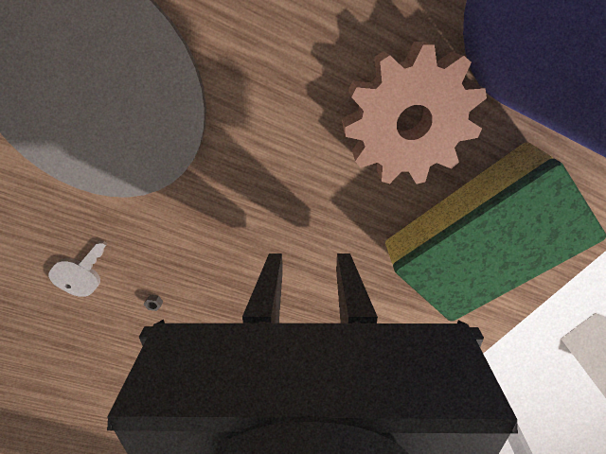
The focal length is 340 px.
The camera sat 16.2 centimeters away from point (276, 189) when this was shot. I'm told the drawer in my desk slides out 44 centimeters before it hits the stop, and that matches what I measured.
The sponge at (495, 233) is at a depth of 14.5 centimeters.
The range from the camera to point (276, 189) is 16.2 centimeters.
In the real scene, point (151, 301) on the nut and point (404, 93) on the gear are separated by 17.2 centimeters, point to point.
